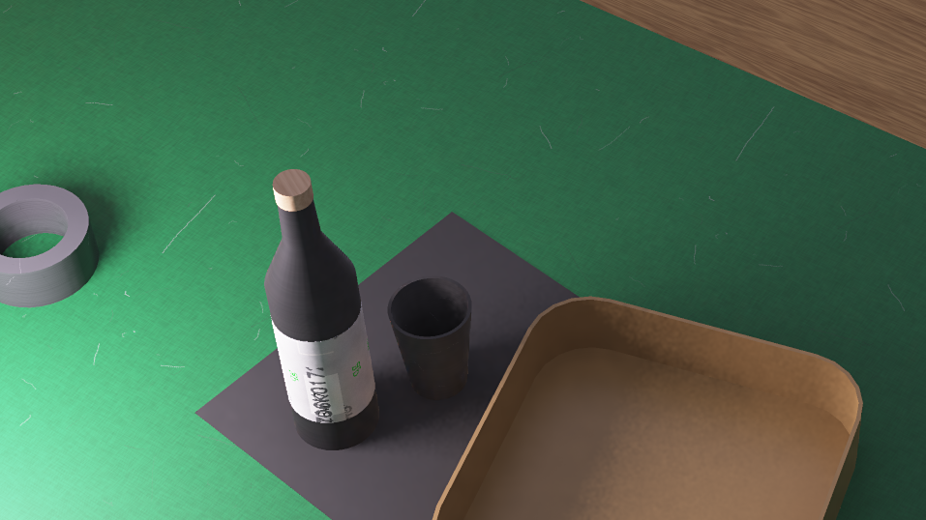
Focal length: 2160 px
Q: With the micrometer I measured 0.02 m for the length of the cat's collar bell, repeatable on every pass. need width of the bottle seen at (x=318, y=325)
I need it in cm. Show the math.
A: Depth ≈ 179.0 cm
Opposite edges: (272, 318), (360, 300)
Size in the image = √((360 − 272)² + (318 − 300)²) = 90 px
True size = depth × size in the image / focal length = 179.0 × 90 / 2160 = 7.5 cm
